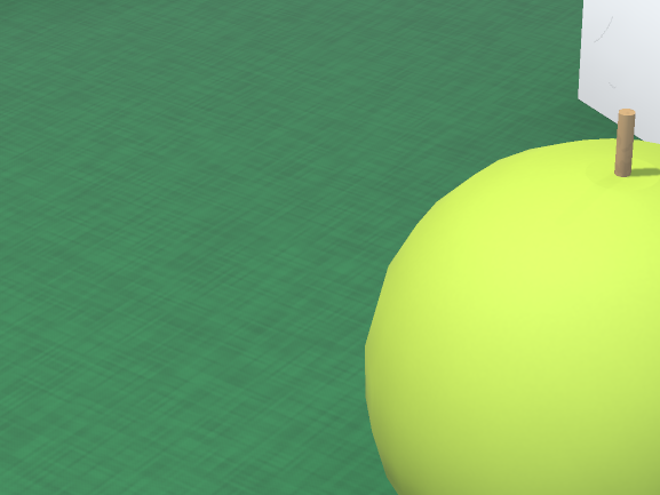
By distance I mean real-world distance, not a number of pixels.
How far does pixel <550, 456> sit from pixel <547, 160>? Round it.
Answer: 0.05 m
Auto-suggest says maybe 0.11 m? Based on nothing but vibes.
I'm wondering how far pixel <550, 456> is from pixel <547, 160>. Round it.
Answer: 0.05 m
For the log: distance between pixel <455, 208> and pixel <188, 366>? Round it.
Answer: 0.1 m
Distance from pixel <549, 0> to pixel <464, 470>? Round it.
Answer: 0.28 m
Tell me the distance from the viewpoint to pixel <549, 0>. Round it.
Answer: 0.54 m
